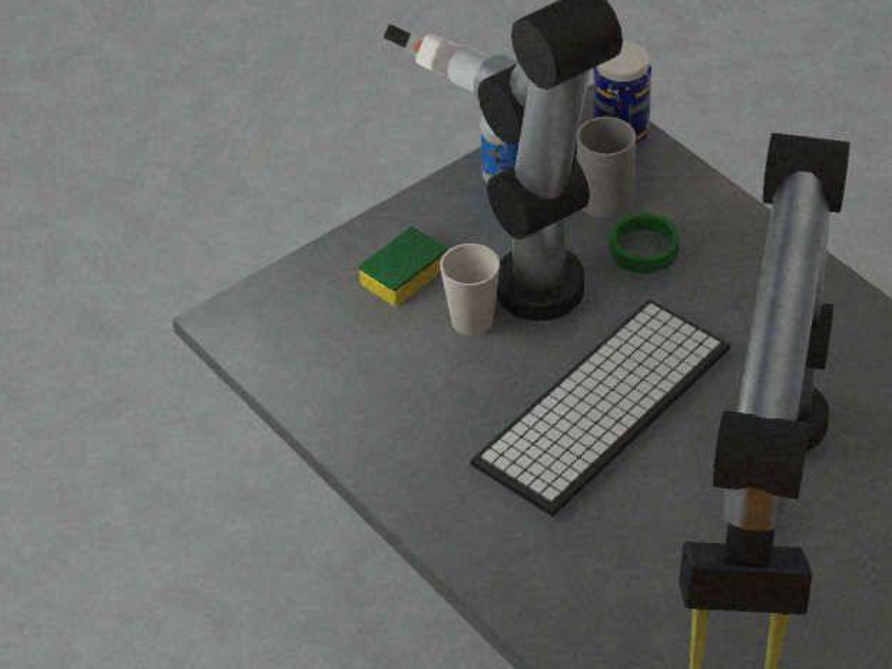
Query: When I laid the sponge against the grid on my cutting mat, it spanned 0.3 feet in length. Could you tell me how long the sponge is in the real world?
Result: 0.3 feet
